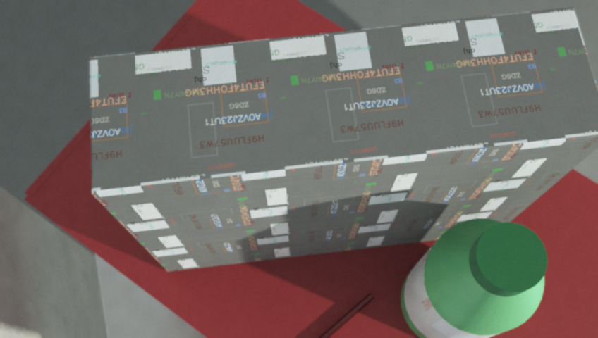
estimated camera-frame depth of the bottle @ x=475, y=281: 11.5 inches
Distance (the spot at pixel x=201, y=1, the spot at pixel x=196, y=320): 8.8 inches
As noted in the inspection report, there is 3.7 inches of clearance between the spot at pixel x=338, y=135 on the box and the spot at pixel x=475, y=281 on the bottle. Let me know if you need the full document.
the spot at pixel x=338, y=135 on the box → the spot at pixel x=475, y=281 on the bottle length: 3.7 inches
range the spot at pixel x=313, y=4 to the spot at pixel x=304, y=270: 58.4 inches
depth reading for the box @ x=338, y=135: 10.5 inches
